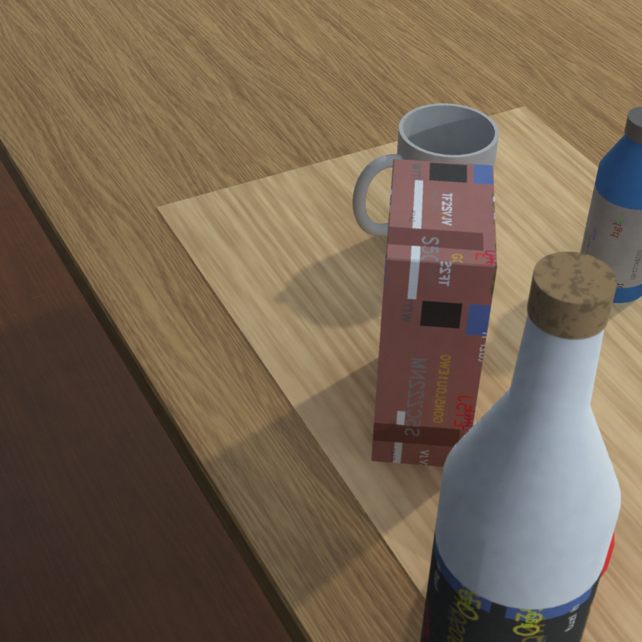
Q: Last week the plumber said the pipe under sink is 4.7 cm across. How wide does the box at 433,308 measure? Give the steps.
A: Distance ≈ 66.0 cm
Endpoints: (382, 309), (488, 317)
Apparent size = √((488 − 382)² + (317 − 309)²) = 106 px
Focal length ≈ 1150 px
True size = distance × apparent size / focal length = 66.0 × 106 / 1150 = 6.1 cm
